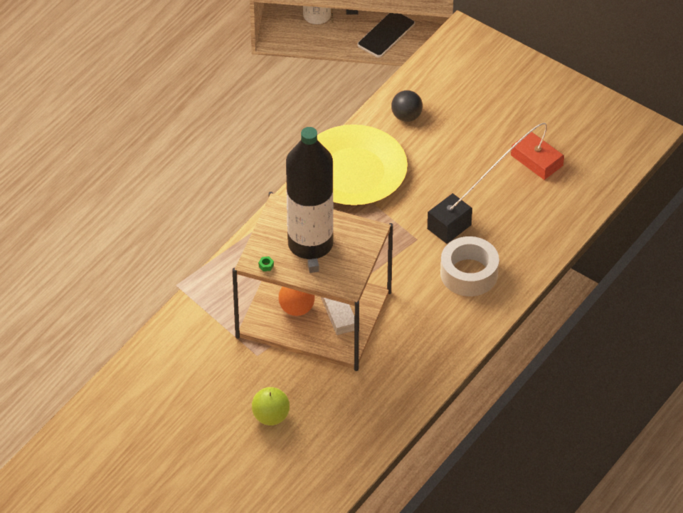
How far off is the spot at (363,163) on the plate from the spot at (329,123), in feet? The distance from the spot at (363,163) on the plate to the spot at (329,123) is 3.1 feet.
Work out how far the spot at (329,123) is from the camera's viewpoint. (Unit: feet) The camera sees the spot at (329,123) at a depth of 21.7 feet.
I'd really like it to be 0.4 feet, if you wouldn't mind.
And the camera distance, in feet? The spot at (329,123) has a depth from the camera of 21.7 feet.
